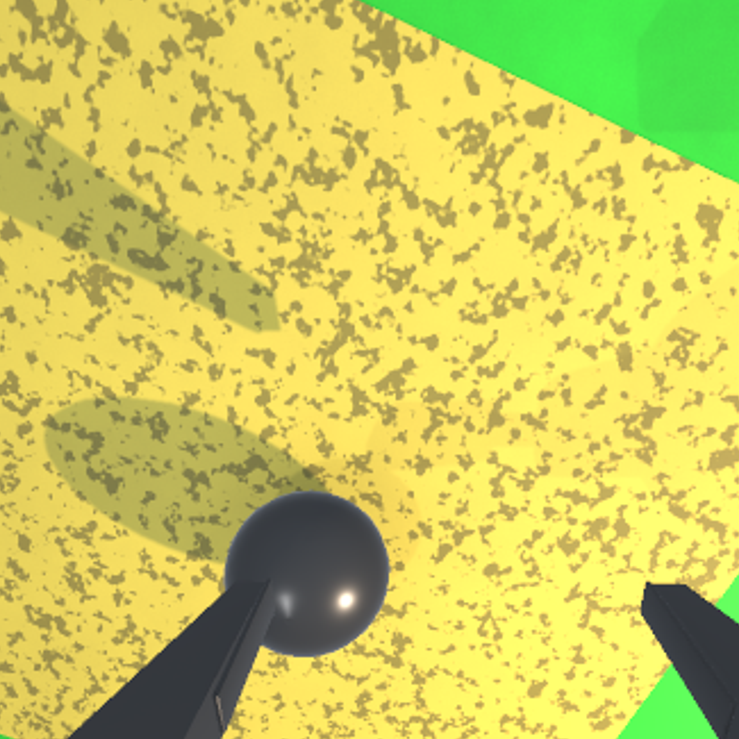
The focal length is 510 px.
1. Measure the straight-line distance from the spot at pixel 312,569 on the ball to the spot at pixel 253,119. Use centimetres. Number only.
14.1
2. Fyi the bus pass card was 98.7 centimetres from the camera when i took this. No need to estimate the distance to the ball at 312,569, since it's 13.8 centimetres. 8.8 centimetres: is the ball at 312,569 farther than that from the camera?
Yes
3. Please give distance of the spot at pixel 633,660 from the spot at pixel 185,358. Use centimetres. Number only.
21.1
